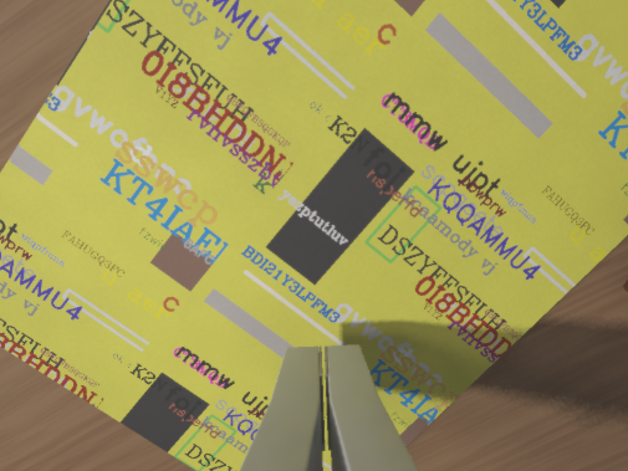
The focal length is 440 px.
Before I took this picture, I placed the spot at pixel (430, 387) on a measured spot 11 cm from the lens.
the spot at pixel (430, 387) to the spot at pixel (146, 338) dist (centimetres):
7.1
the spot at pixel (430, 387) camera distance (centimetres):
11
